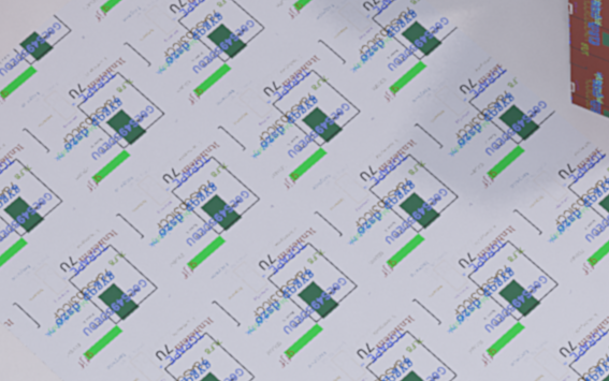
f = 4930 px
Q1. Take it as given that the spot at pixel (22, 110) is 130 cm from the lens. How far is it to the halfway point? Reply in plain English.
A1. That comes to 65 cm.

